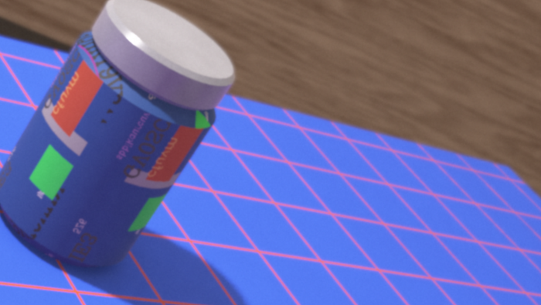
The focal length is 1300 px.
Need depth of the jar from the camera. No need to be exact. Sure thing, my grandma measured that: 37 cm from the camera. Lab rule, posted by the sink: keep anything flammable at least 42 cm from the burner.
37 cm
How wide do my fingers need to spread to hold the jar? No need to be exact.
5 cm
